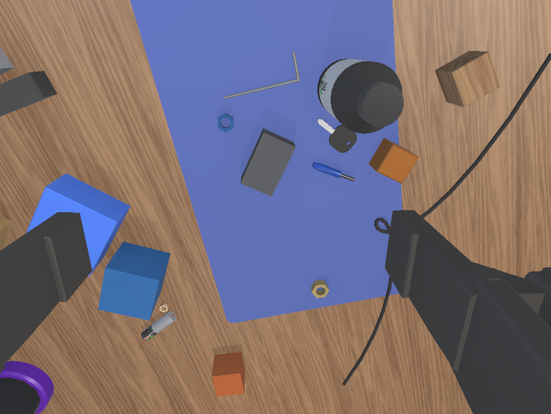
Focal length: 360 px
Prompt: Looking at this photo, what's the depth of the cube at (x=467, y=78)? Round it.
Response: I'd estimate 34 cm.

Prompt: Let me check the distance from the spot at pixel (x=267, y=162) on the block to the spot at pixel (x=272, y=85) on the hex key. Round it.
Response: The distance is about 8 cm.

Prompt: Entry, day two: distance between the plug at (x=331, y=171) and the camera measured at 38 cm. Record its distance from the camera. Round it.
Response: That's given as 38 cm.

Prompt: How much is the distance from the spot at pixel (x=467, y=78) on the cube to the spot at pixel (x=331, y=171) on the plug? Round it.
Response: Straight line: 15 cm.

